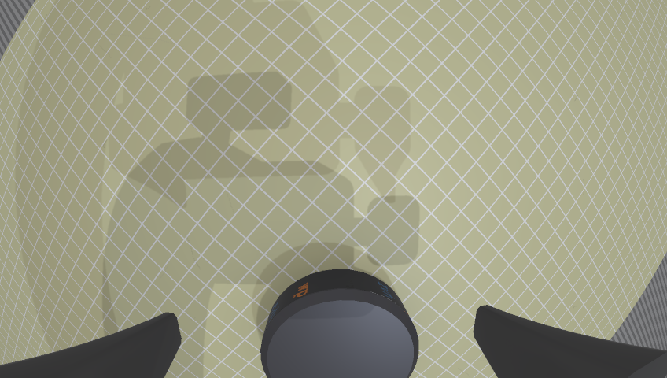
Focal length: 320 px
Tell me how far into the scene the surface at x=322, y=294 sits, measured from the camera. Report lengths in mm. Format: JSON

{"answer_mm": 147}

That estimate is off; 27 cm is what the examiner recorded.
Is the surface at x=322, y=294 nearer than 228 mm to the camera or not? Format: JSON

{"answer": false}

